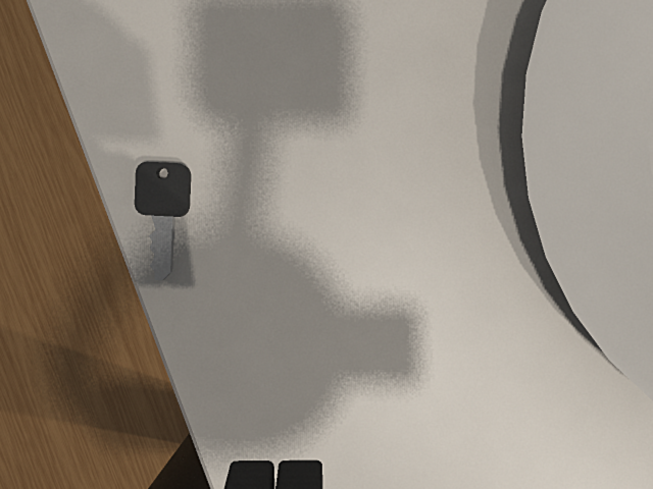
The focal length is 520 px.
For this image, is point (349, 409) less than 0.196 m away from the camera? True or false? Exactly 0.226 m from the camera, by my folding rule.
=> False
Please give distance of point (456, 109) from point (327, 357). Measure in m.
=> 0.12 m
